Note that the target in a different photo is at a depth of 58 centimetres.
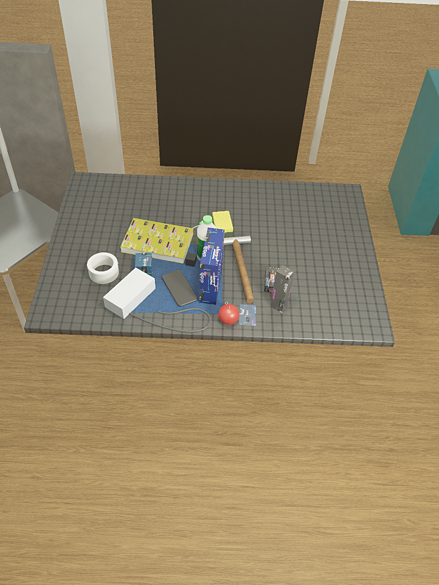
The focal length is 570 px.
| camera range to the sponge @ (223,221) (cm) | 212 |
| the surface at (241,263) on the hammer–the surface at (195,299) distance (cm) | 22 |
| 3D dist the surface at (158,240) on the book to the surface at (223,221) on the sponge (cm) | 26 |
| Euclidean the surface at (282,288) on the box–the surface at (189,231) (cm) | 46 |
